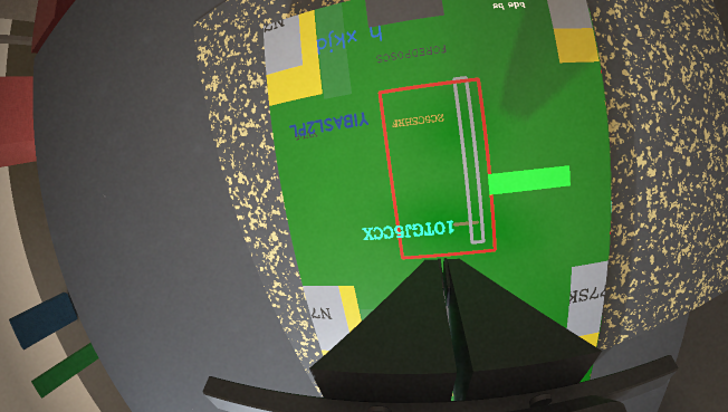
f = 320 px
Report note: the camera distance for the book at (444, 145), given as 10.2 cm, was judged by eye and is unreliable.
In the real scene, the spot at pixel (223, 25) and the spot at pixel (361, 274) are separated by 15.9 cm, point to point.
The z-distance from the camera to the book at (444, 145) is 12.3 cm.
